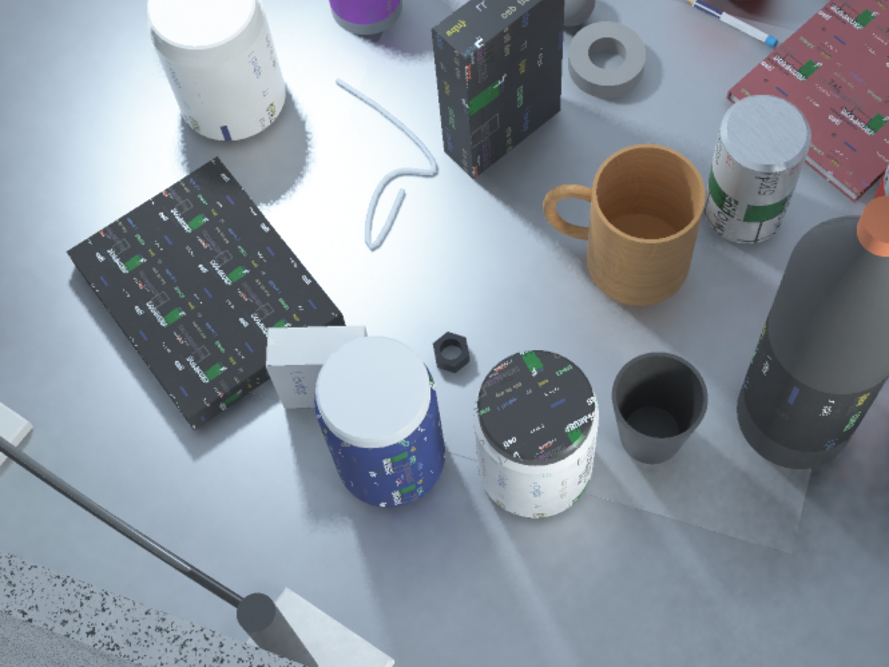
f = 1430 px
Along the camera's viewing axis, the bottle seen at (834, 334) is 84.4 cm out.
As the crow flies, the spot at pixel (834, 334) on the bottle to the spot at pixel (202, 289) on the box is 49.4 cm.
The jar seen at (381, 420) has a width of 7.6 cm.
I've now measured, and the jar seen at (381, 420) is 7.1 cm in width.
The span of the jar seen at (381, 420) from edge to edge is 7.1 cm.
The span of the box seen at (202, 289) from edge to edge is 12.7 cm.
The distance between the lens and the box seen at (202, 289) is 101.2 cm.
